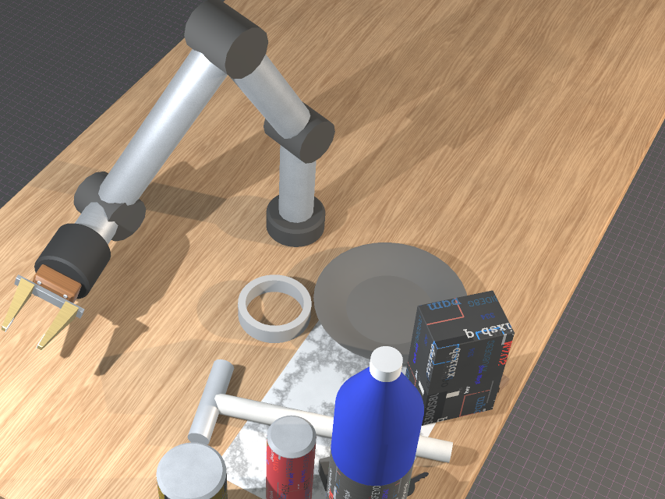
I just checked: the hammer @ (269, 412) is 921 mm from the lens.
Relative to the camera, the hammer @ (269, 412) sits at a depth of 921 mm.
